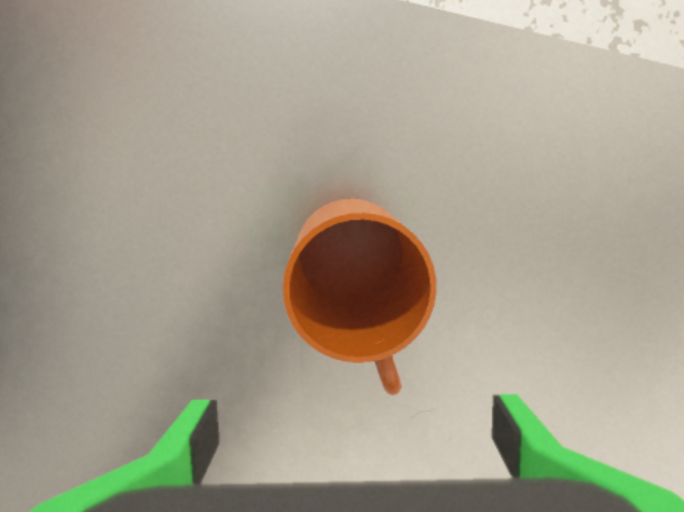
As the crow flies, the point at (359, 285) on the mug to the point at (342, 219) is 0.11 m.
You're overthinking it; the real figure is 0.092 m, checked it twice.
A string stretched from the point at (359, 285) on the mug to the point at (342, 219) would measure 0.092 m.
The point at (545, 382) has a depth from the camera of 0.304 m.
